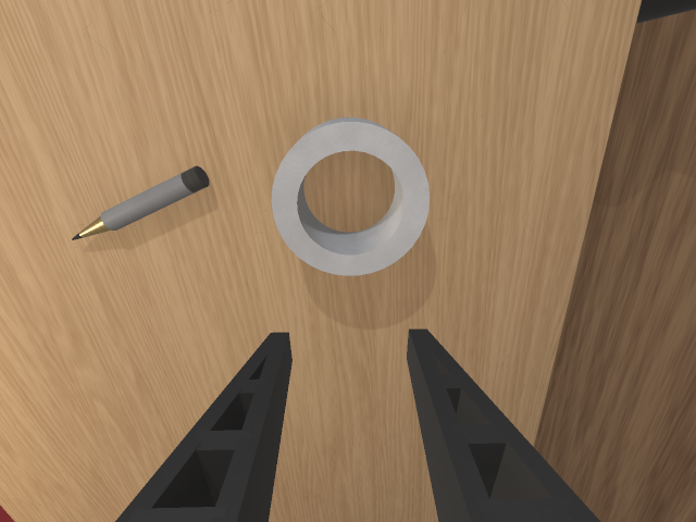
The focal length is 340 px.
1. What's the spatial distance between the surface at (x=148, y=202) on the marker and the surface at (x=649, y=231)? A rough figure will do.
I get 51 centimetres.
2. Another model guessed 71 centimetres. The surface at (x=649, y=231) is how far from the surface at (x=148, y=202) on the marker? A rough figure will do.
Looks like 51 centimetres.
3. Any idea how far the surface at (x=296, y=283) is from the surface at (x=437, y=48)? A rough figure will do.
That's roughly 22 centimetres.
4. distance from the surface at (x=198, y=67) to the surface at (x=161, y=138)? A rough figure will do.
Around 6 centimetres, point to point.
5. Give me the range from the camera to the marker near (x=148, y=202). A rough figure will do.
The depth is 27 centimetres.
